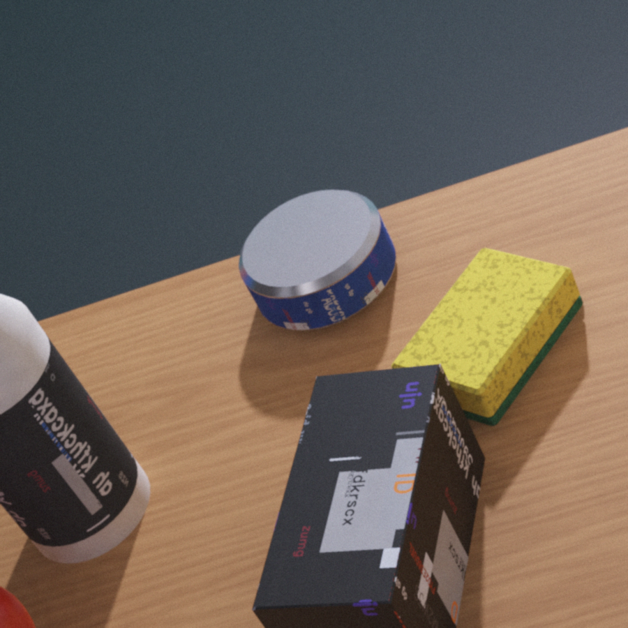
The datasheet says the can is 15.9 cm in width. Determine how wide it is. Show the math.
True size = 15.9 cm (given)
Answer: 15.9 cm
